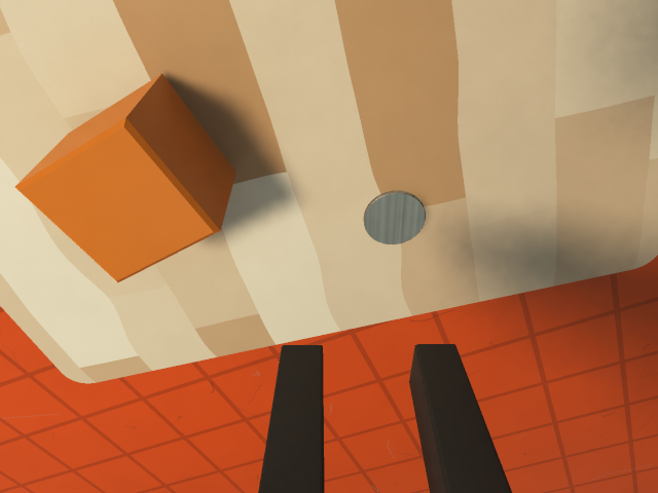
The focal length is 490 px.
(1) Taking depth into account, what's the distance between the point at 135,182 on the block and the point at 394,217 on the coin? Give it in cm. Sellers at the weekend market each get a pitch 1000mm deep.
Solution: Approx. 9.4 centimetres
